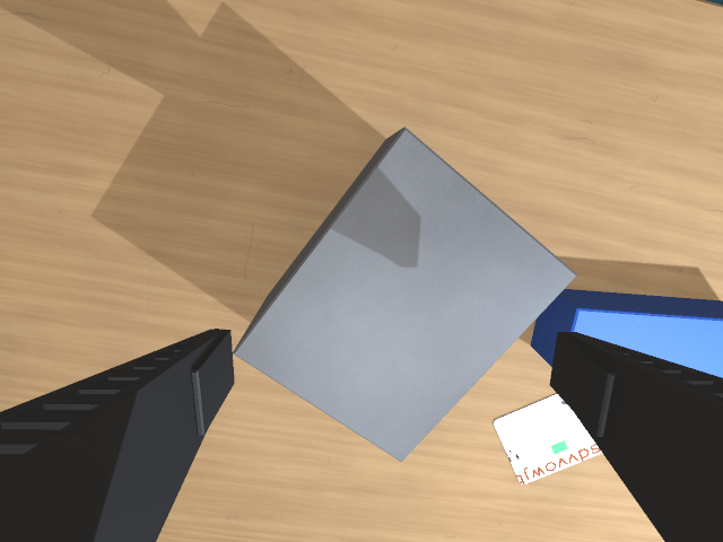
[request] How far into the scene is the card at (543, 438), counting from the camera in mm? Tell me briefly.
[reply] Close to 241 millimetres.
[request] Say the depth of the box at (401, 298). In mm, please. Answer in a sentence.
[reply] It's 143 millimetres away.
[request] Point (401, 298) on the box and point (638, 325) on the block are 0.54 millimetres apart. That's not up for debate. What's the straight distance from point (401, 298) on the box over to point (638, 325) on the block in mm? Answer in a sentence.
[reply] 0.54 millimetres can't be right. It looks like about 126 millimetres.
